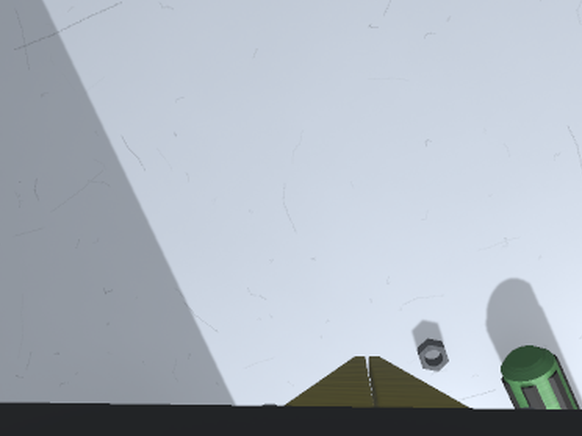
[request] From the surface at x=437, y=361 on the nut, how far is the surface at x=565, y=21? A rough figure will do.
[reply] 5 in
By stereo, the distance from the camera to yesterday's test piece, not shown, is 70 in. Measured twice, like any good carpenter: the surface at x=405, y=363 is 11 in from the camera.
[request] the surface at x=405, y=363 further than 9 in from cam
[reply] yes
